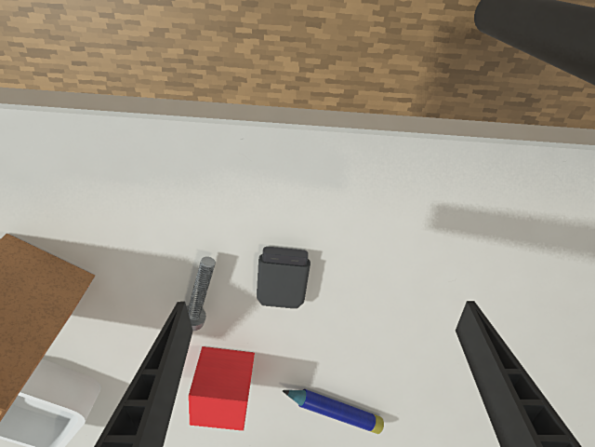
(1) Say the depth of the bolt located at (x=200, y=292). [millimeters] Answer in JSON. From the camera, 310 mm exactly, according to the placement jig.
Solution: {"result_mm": 310}
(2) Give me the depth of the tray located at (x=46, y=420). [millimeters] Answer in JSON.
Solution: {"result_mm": 458}
